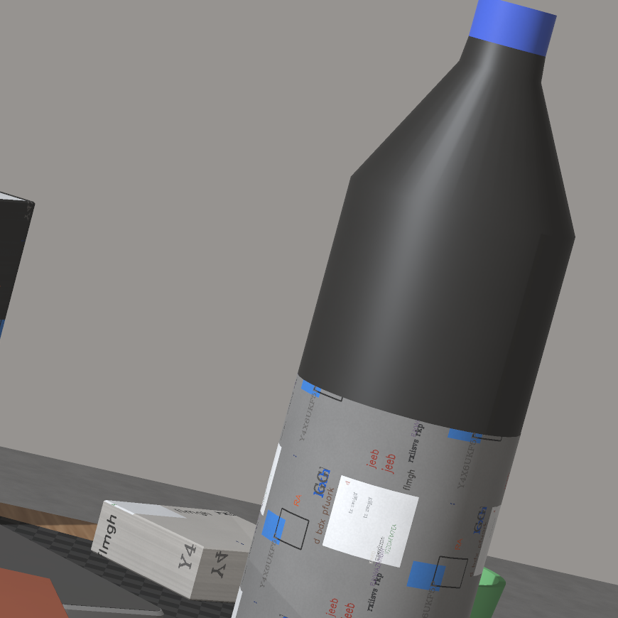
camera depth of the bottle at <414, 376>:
116 centimeters
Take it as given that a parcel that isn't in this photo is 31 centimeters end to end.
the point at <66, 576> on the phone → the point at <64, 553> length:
9 centimeters
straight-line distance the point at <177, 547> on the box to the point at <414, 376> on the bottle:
39 centimeters
